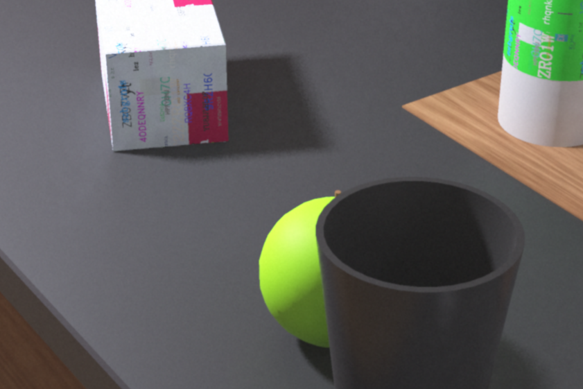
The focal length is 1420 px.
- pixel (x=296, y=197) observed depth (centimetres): 73.3
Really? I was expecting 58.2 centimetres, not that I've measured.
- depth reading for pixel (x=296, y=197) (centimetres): 73.3
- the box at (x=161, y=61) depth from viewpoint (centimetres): 74.9
